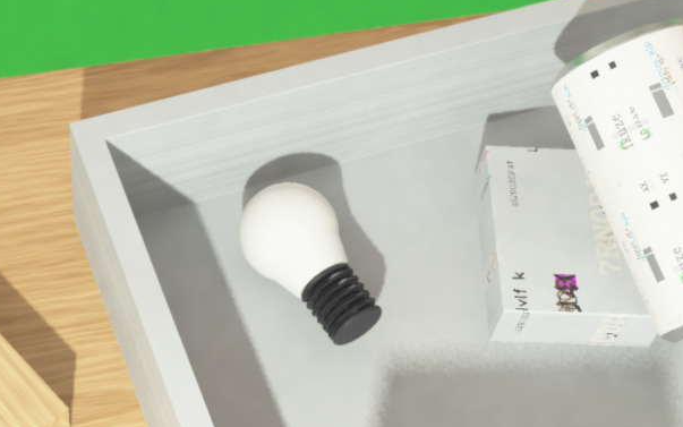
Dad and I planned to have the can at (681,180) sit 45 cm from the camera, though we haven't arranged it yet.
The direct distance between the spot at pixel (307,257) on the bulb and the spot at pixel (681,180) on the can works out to 15.4 cm.
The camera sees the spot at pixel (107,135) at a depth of 61.6 cm.
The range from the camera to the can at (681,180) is 61.1 cm.
